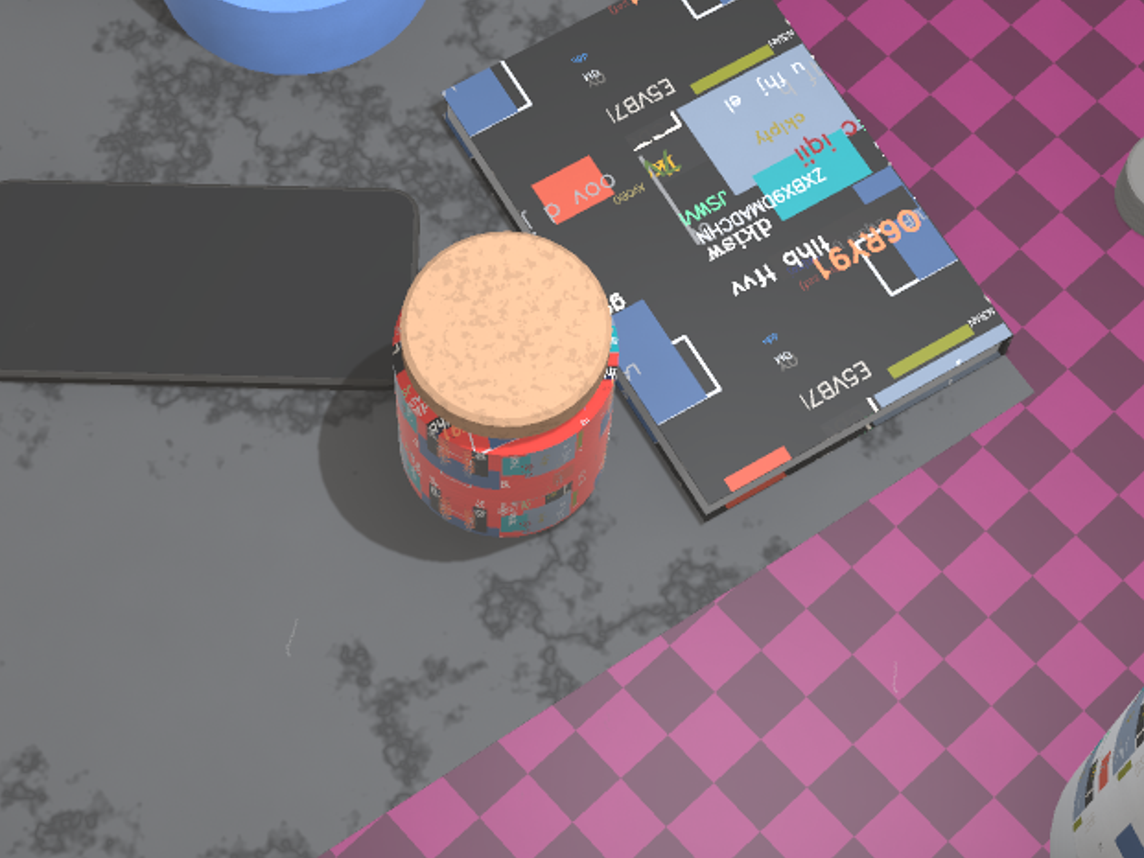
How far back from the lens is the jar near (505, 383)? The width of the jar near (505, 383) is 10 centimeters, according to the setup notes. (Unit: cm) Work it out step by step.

Actual size = 10.0 cm (from the question)
Edges: (395, 384), (614, 384)
Size in the image = 614 - 395 = 219 px
Focal length: about 2740 px
Distance = focal length * actual size / size in the image = 2740 * 10.0 / 219 = 125.1 cm
